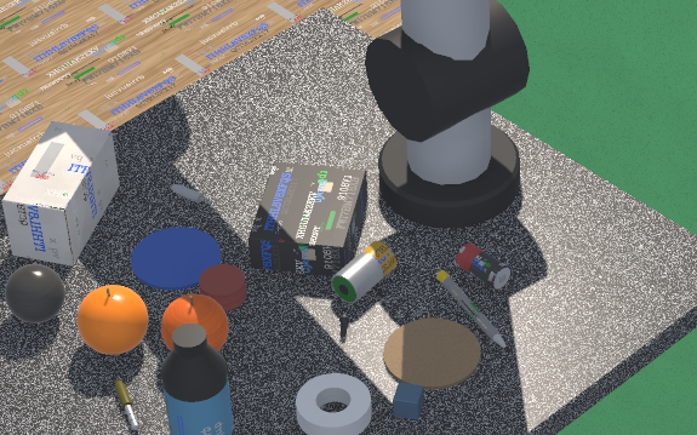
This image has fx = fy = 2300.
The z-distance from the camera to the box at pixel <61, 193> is 225 cm.
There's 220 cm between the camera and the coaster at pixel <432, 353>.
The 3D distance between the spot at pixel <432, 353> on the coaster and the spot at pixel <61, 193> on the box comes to 41 cm.
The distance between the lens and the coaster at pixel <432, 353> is 220 cm.
